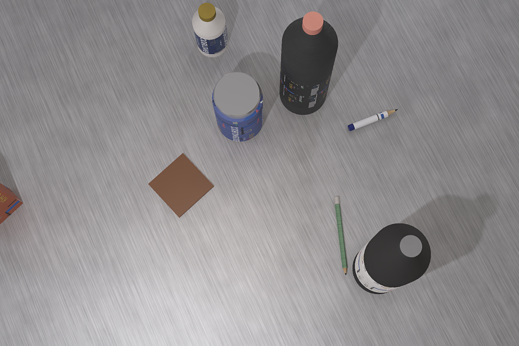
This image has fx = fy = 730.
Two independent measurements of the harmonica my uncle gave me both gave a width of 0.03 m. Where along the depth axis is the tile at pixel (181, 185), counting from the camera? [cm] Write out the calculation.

Real span ≈ 8.3 cm
Edges: (163, 200), (197, 169)
Span in pixels = sqrt((197 - 163)^2 + (200 - 169)^2) = 46 px
Distance from the camera = focal length * real span / span in pixels = 730 * 8.3 / 46 = 131.7 cm
